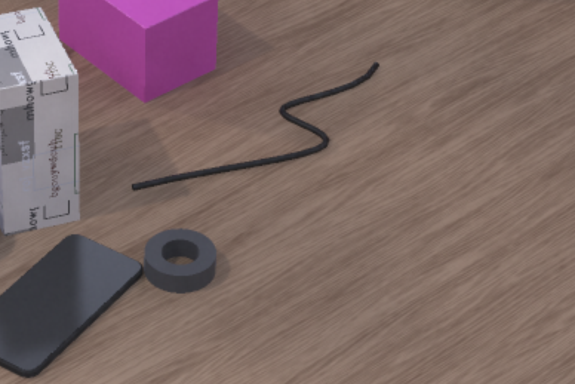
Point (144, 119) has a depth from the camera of 2.02 metres.
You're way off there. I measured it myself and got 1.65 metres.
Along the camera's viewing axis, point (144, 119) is 1.65 metres out.
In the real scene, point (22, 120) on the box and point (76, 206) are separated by 0.09 metres, point to point.
